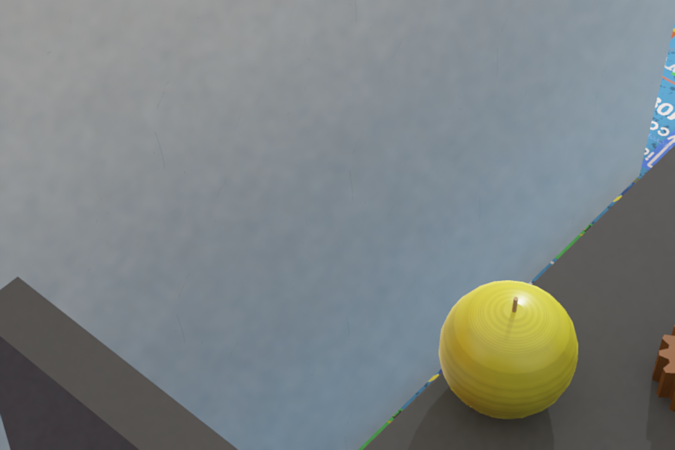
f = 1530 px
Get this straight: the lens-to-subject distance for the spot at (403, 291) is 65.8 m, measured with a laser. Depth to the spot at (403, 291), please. Roughly 65.8 in. The 65.8 m figure must have the wrong number or unit.
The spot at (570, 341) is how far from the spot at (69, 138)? 16.6 in
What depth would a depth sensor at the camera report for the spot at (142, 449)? 18.4 in
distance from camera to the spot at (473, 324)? 31.2 in
